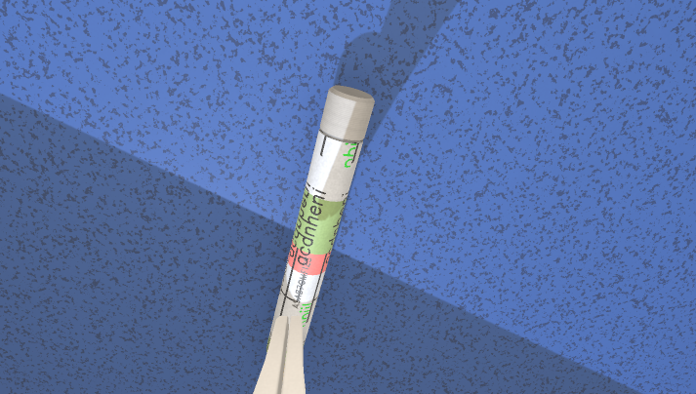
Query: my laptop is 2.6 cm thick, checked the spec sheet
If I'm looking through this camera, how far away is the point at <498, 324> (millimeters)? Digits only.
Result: 177
